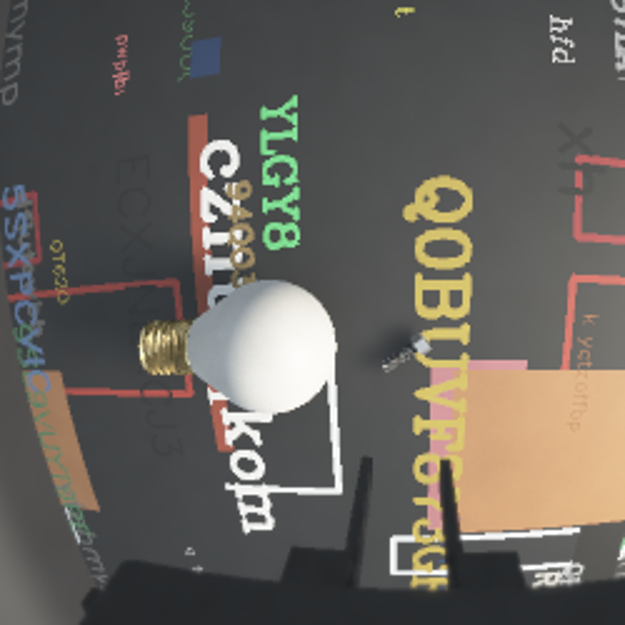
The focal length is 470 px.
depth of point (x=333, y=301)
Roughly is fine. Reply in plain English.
0.23 meters.
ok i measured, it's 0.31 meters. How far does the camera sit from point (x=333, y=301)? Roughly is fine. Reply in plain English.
The camera is 0.31 meters from point (x=333, y=301).
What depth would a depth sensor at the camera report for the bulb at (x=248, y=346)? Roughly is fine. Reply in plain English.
The camera is 0.24 meters from the bulb at (x=248, y=346).
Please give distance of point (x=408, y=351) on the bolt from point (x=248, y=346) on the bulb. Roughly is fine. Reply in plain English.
Straight line: 0.11 meters.
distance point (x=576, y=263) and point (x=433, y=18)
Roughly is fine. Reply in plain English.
Straight line: 0.19 meters.
